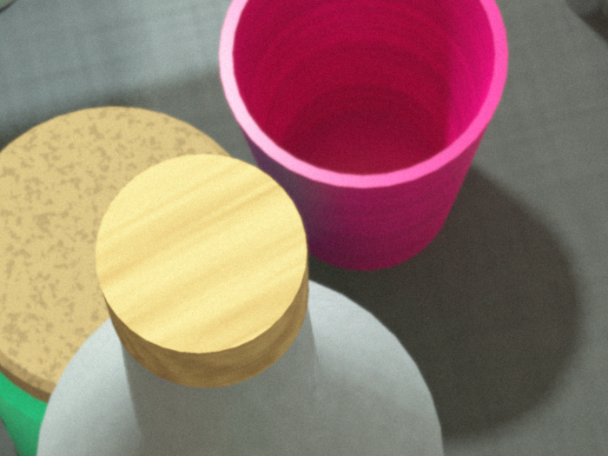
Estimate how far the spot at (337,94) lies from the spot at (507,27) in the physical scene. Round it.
roughly 0.06 metres
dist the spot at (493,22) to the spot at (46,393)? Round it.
About 0.14 metres apart.
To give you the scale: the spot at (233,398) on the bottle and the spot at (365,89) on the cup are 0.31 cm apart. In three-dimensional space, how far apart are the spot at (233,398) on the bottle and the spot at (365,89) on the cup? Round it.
Roughly 0.31 metres. The 0.31 cm figure must have the wrong number or unit.
